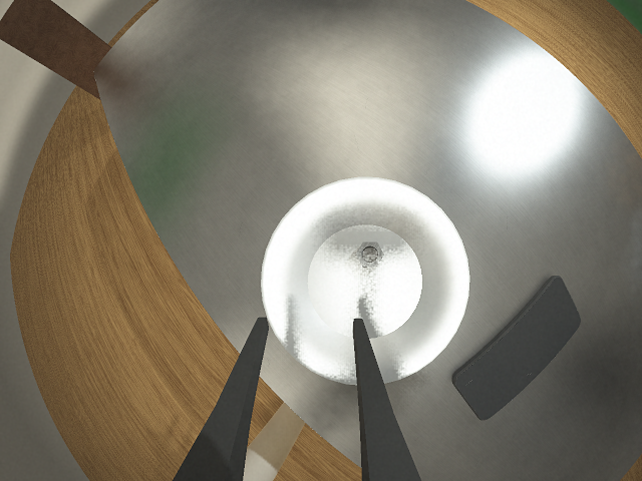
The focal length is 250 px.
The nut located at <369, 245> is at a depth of 0.193 m.
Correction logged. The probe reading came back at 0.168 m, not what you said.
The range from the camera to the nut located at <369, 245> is 0.168 m.
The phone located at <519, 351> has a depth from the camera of 0.138 m.
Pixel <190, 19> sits 0.286 m from the camera.
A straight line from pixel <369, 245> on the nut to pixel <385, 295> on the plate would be 0.037 m long.
